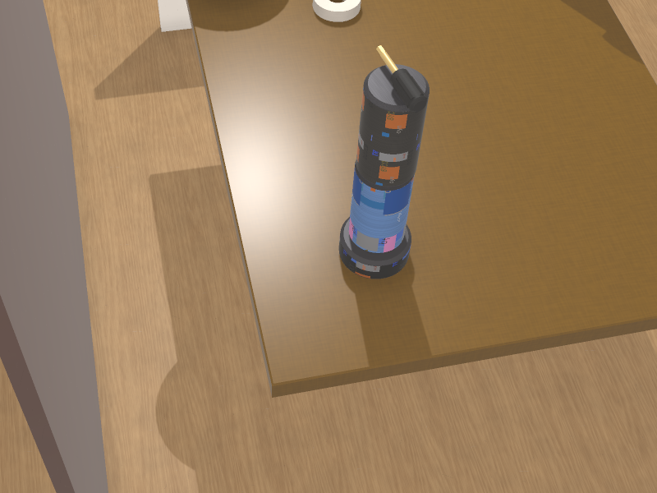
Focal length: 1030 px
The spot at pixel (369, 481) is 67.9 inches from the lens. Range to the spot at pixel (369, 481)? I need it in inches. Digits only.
67.9
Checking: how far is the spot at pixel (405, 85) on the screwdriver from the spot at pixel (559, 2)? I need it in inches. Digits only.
25.3
